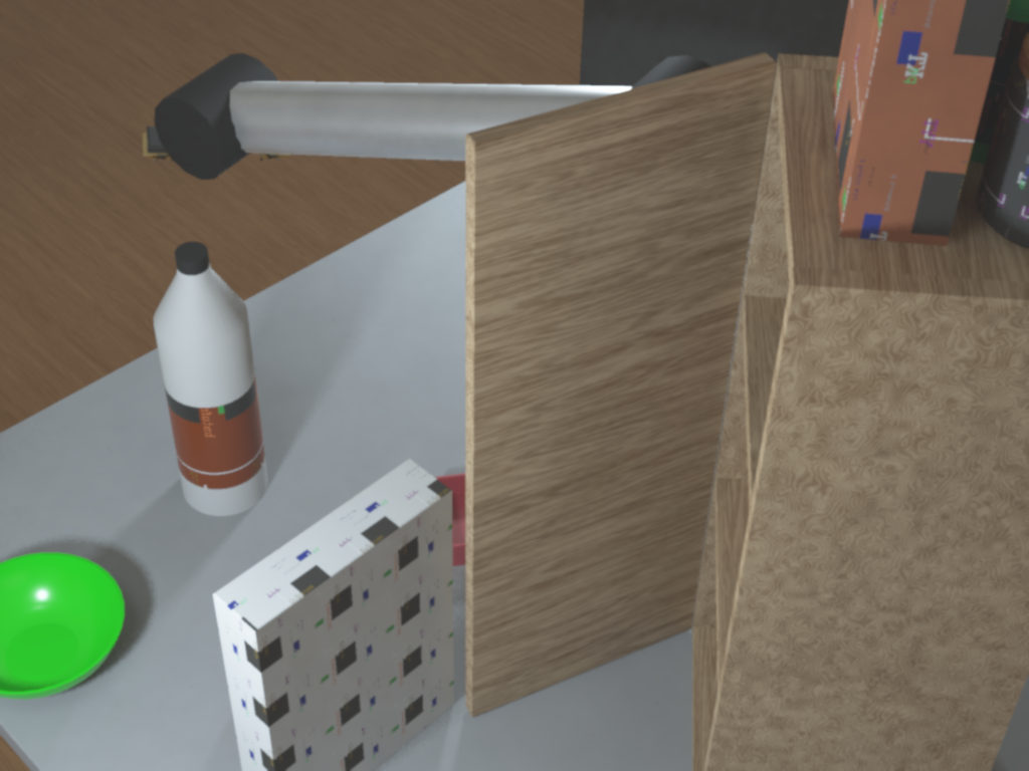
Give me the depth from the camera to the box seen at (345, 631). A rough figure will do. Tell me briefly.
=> The camera is 1.3 metres from the box seen at (345, 631).
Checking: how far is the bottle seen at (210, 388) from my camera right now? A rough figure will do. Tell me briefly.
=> I'd estimate 1.6 metres.
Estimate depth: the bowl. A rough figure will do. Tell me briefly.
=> 1.6 metres from the camera.
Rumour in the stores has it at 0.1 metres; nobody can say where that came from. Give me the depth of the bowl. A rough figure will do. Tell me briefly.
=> About 1.6 metres.
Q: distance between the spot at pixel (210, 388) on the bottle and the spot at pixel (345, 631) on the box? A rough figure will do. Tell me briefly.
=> Looks like 0.4 metres.
